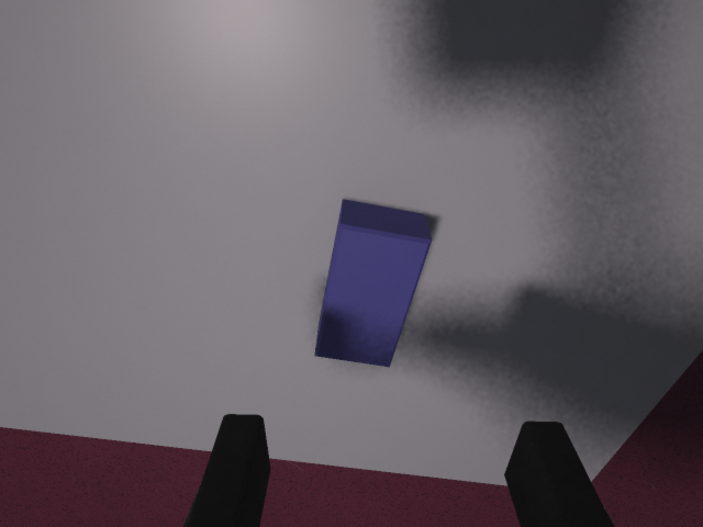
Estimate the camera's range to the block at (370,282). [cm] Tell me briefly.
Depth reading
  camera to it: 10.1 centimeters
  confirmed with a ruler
The camera sees the block at (370,282) at a depth of 10.1 centimeters.
